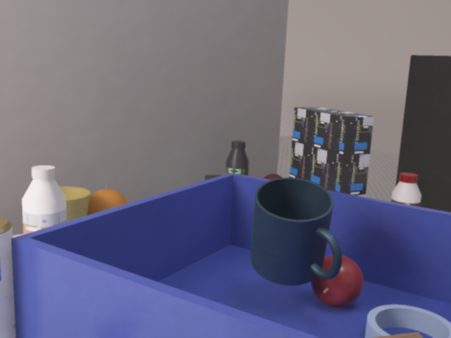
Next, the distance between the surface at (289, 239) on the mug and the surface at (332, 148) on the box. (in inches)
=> 16
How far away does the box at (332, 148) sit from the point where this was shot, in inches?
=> 36
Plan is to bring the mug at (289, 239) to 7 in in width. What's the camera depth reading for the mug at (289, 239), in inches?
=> 22
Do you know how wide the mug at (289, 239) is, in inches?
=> 4
